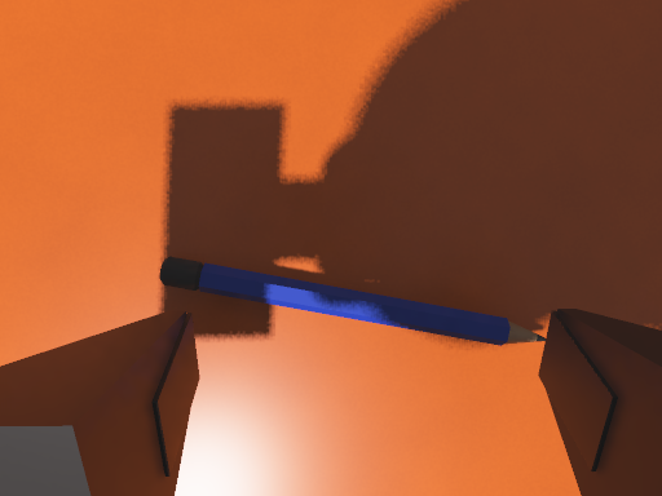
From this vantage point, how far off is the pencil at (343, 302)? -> ~5.2 in.
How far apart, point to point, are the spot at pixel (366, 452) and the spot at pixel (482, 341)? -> ~1.6 in.
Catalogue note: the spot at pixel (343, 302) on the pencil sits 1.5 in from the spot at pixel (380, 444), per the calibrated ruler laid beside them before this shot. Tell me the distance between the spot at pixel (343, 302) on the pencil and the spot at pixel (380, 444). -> 1.5 in.
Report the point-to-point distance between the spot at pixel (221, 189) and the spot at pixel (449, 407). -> ~3 in.
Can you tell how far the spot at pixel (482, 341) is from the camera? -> ~5.1 in.
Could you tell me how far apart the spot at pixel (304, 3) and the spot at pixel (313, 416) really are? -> ~3.9 in.
